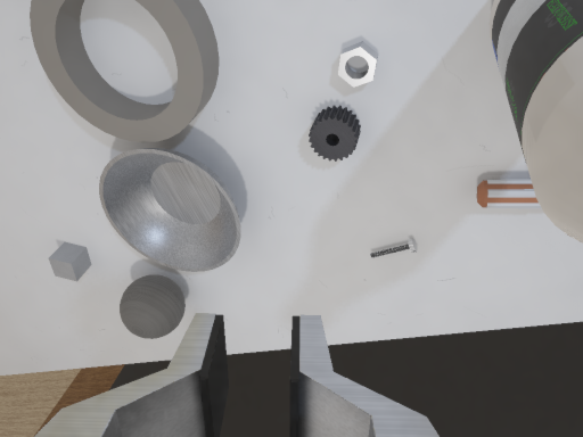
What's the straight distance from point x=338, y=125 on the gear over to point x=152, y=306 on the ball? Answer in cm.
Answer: 21.7
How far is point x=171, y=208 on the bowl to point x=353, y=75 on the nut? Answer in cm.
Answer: 17.7
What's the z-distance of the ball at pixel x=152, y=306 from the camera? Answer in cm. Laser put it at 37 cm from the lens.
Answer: 37
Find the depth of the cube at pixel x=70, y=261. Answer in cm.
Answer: 39.9
